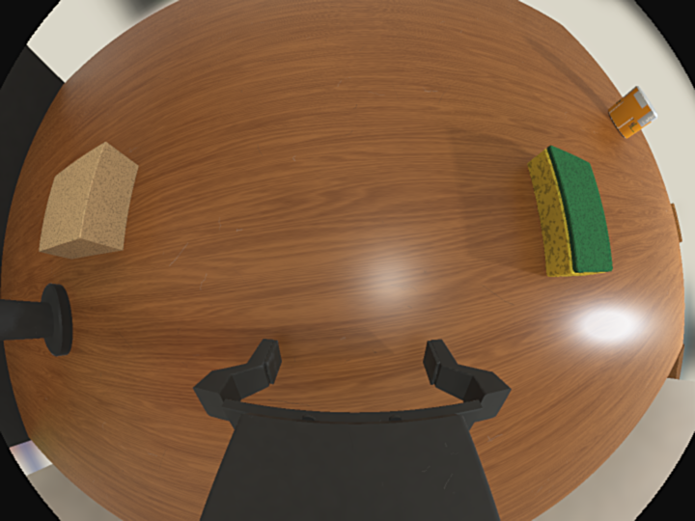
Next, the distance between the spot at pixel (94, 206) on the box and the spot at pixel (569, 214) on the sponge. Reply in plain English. That's roughly 375 mm.
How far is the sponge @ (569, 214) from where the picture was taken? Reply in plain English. The depth is 126 mm.
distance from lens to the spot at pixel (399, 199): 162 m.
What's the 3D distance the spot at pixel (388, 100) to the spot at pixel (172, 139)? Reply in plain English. approx 207 mm
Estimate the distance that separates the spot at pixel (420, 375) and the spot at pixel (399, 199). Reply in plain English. Just about 122 mm.
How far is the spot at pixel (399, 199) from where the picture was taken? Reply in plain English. It looks closer to 162 mm, so I'd double-check that 162 m.
